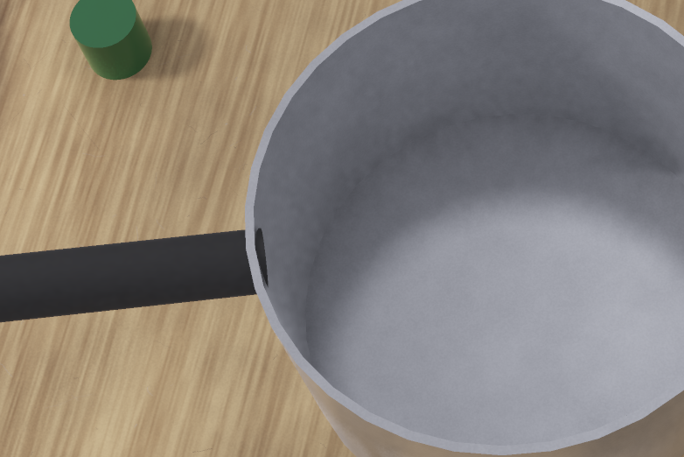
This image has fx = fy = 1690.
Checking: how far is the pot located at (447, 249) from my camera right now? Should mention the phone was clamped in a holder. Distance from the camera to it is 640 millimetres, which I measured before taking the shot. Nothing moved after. Based on your figure, 640 millimetres.
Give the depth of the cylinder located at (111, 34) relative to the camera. Depth: 674 millimetres.
